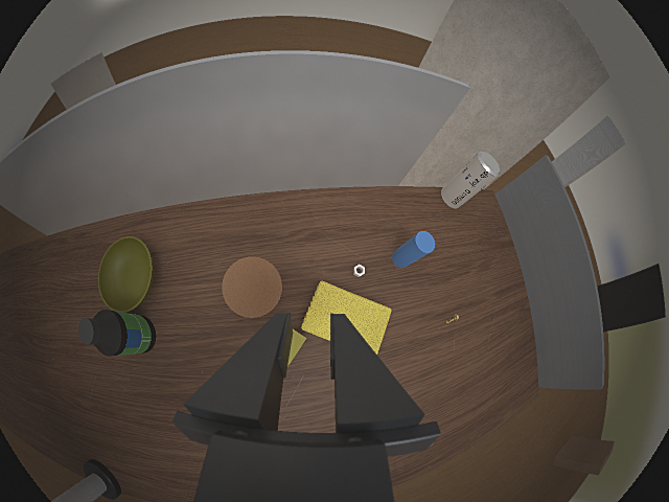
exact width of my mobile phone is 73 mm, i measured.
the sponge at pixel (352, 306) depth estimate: 303 mm
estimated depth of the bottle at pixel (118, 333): 181 mm
